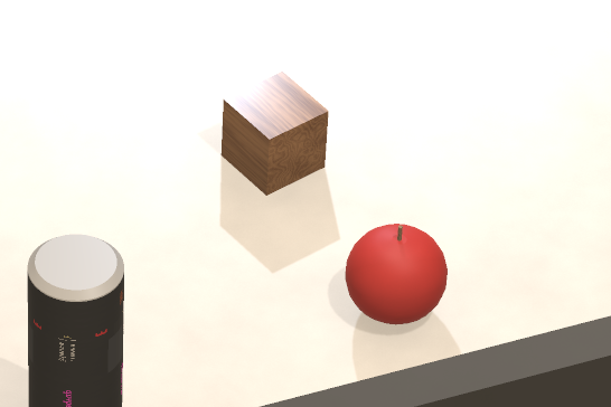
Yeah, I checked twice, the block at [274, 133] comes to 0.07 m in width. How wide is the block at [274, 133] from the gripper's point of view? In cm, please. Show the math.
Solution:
Physical span ≈ 7.0 cm, as given
Answer: 7.0 cm
